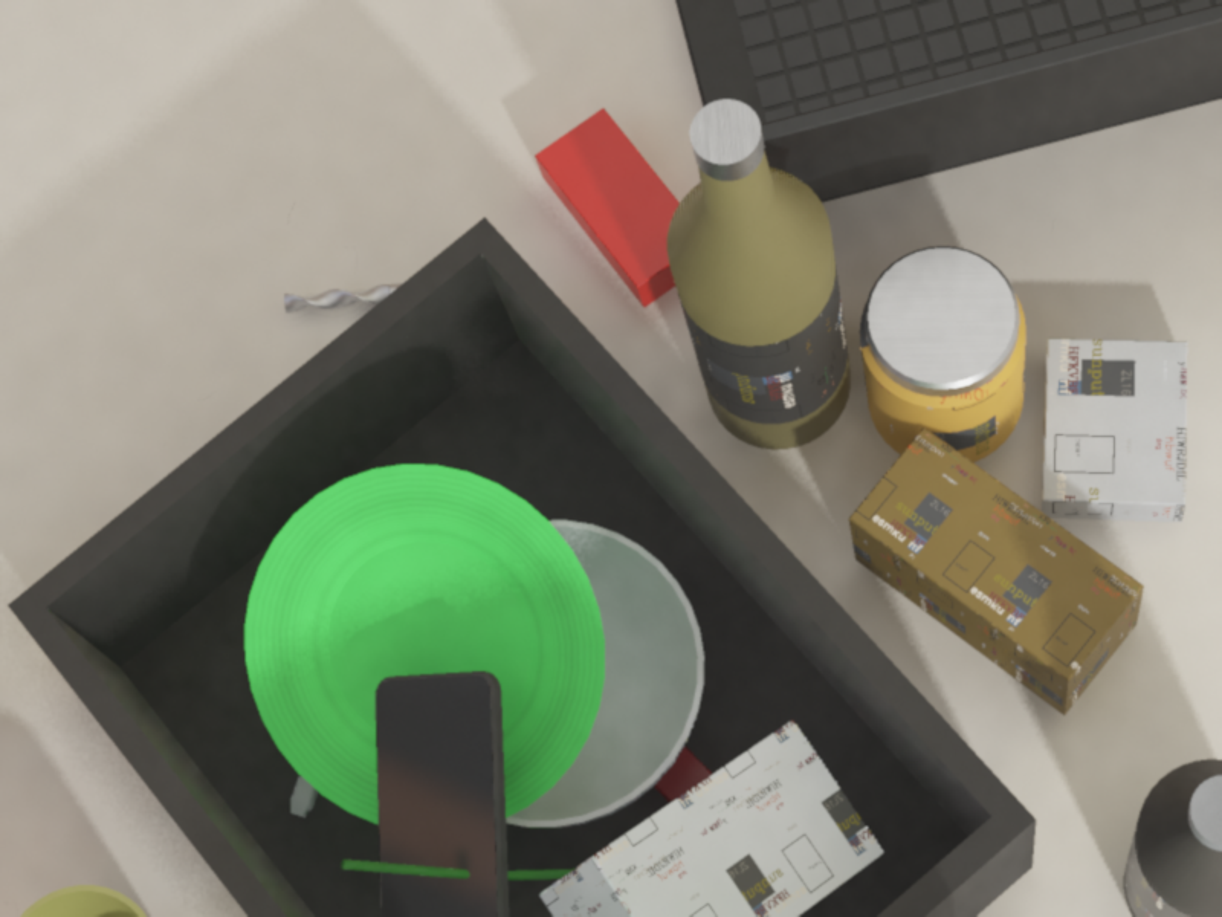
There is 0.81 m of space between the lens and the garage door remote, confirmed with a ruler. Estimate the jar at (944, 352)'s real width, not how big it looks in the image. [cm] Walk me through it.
Depth ≈ 129.3 cm
Opposite edges: (862, 351), (1024, 356)
Size in the image = sqrt((1024 - 862)^2 + (356 - 351)^2) = 162 px
Focal length ≈ 2680 px
Real size = depth * size in the image / focal length = 129.3 * 162 / 2680 = 7.8 cm
